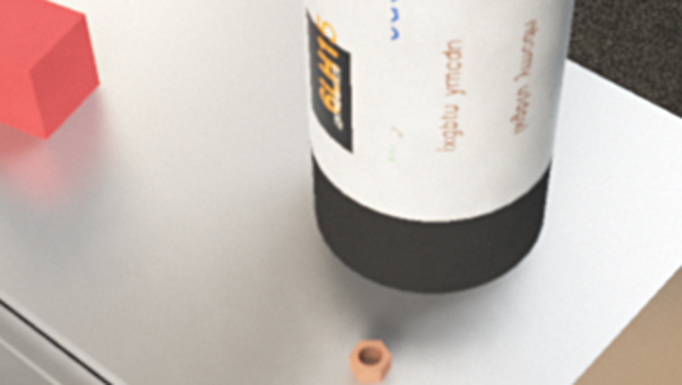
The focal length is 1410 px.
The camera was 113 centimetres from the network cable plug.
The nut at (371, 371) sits 47 centimetres from the camera.
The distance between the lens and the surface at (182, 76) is 59 centimetres.
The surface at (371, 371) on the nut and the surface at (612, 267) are 10 centimetres apart.
